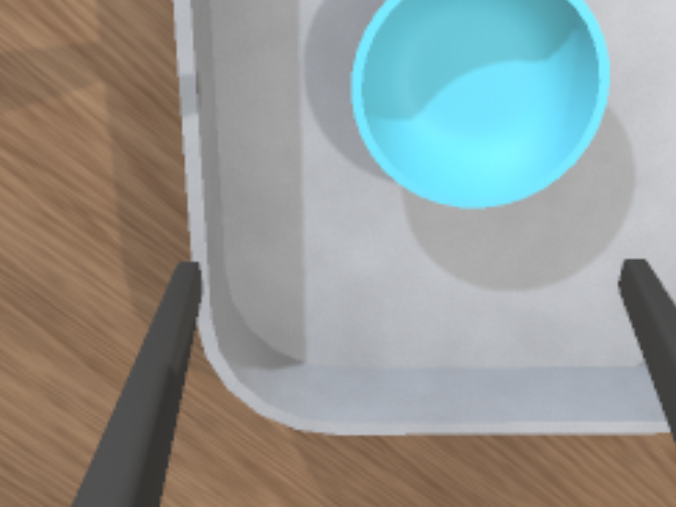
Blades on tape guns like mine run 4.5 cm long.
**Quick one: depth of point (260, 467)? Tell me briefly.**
33 cm or so.

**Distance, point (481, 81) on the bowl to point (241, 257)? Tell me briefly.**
Around 10 cm.

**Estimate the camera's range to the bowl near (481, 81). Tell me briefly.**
Its depth is about 25.7 cm.

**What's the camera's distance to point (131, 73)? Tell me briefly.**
Depth: 26.5 cm.

